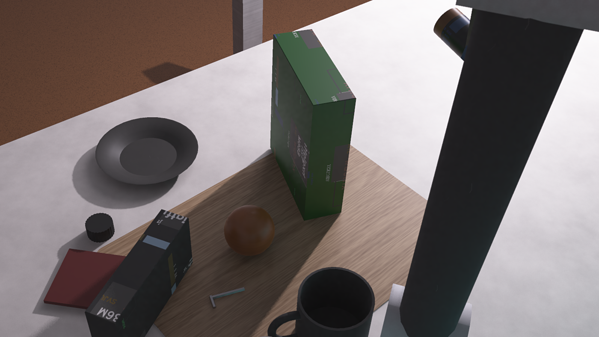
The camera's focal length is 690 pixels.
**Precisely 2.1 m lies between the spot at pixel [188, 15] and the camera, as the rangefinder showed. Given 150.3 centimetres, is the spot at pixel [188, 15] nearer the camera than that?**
No

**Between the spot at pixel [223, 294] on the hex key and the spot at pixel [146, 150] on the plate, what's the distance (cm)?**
22 centimetres

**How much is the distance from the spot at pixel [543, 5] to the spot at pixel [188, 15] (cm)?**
195.6 centimetres

